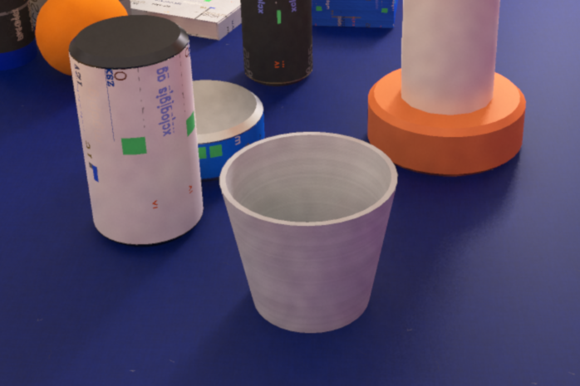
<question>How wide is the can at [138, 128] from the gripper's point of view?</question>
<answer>0.064m</answer>
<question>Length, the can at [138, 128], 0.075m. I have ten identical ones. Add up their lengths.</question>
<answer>0.75m</answer>
